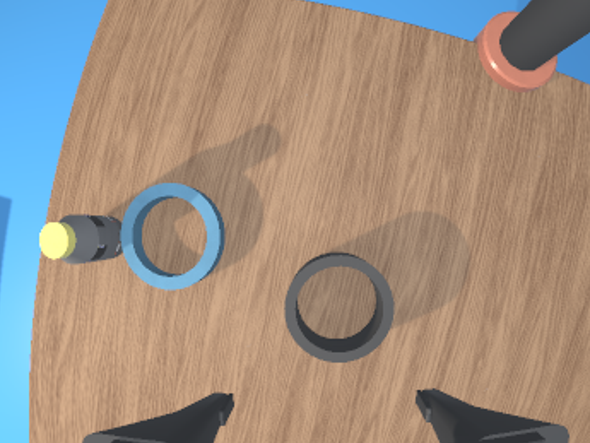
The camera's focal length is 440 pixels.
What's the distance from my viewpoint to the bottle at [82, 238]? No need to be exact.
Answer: About 35cm.
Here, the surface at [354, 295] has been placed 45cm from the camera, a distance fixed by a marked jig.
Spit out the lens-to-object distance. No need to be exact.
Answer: 45cm.
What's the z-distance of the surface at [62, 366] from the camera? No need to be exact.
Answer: About 47cm.
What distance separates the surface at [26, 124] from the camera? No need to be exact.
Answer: About 132cm.
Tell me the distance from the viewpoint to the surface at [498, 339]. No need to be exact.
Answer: About 44cm.
